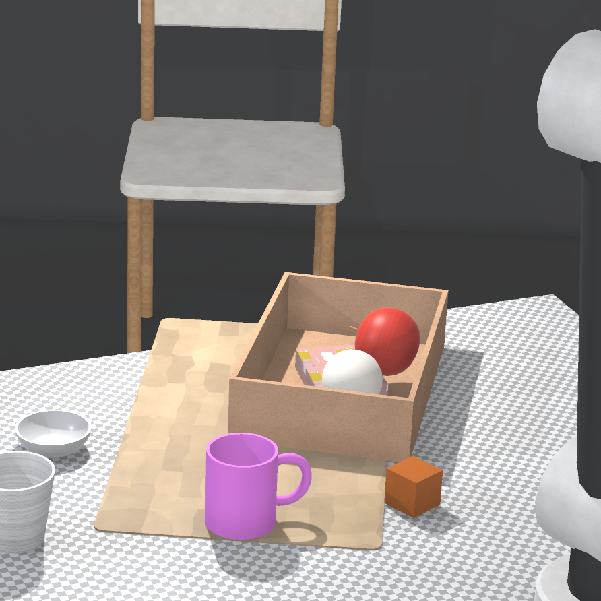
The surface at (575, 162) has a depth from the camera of 15.6 ft.
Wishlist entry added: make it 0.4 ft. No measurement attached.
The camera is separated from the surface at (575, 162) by 15.6 ft.
